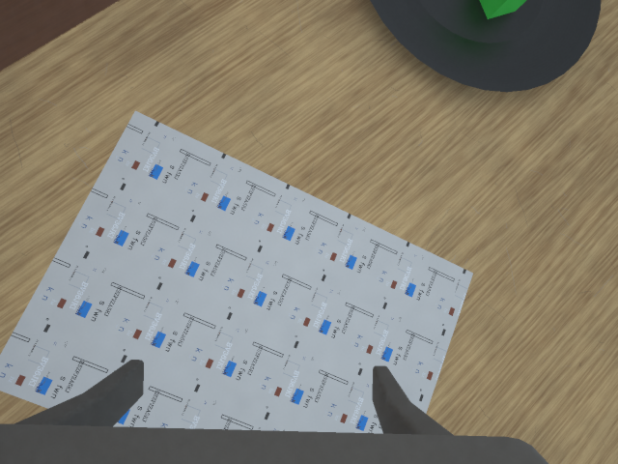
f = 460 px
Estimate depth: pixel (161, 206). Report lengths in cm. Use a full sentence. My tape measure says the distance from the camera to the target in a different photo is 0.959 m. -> Relative to the camera, pixel (161, 206) sits at a depth of 33.8 cm.
